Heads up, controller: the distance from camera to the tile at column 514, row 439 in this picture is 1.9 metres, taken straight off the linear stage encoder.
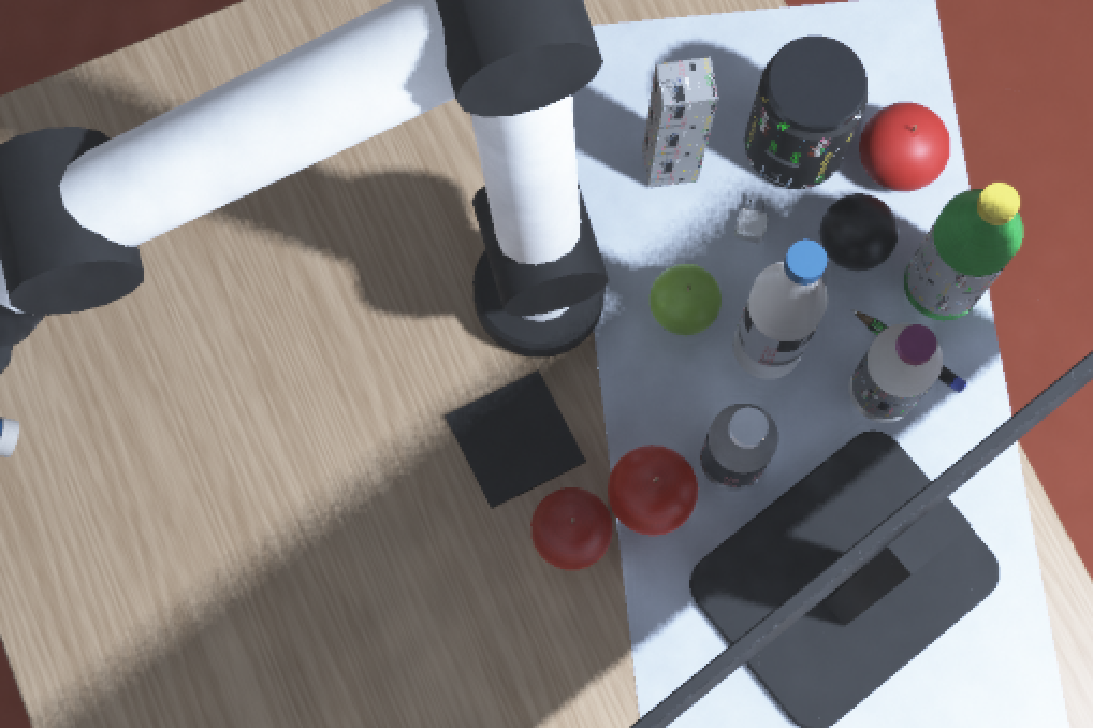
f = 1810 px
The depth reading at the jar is 1.8 metres.
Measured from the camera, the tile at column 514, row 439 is 1.9 metres away.
